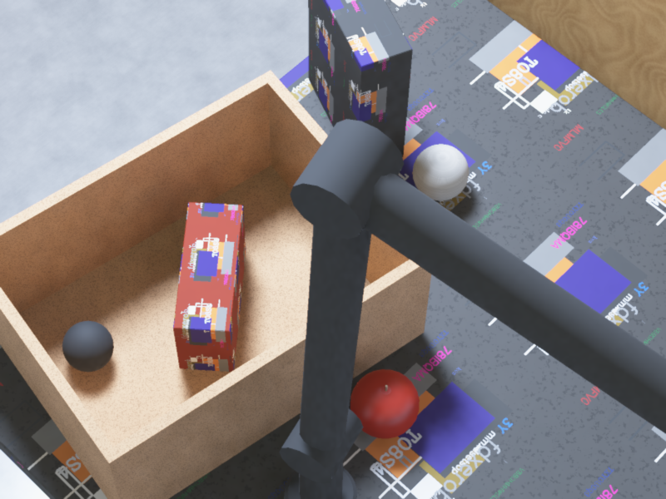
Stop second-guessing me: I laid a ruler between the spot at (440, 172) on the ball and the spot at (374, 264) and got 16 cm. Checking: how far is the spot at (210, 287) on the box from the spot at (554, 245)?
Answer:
about 47 cm
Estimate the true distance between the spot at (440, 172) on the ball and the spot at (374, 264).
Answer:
16 cm
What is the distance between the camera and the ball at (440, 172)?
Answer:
about 209 cm
